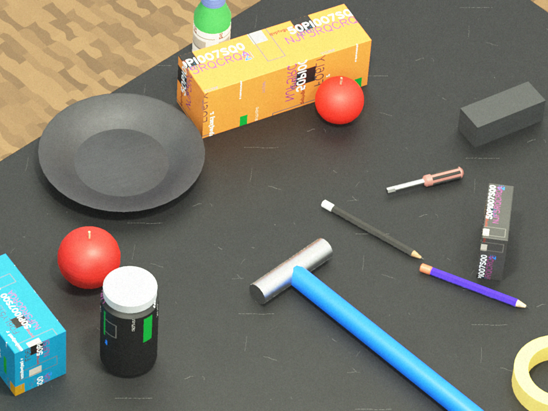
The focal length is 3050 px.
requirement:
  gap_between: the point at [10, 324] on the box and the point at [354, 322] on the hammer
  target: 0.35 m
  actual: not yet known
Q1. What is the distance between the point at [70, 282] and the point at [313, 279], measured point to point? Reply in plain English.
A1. Roughly 0.28 m.

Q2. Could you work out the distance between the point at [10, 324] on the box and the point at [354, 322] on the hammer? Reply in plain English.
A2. roughly 0.4 m

